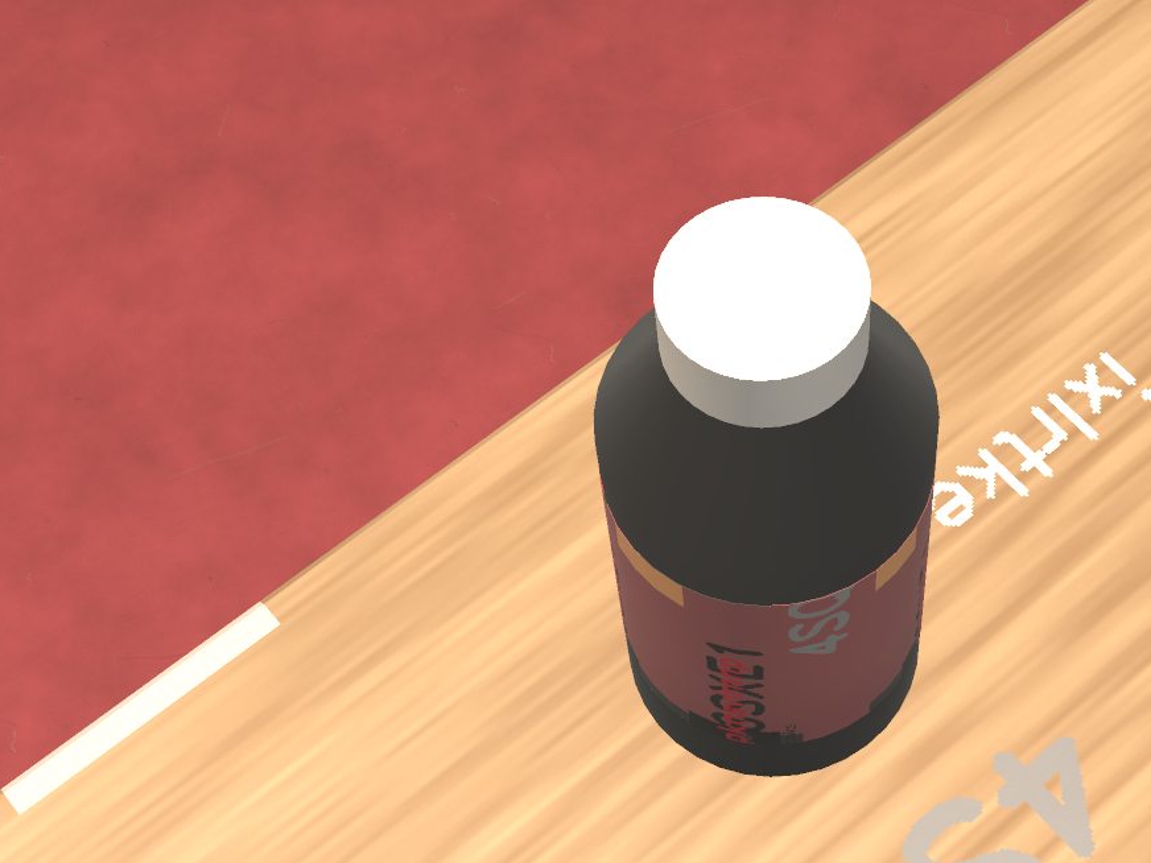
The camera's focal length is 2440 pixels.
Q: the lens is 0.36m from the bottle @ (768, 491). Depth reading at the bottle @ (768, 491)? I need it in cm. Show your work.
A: Distance ≈ 36.0 cm, as given
There's nothing to calculate: the depth is 36.0 cm.
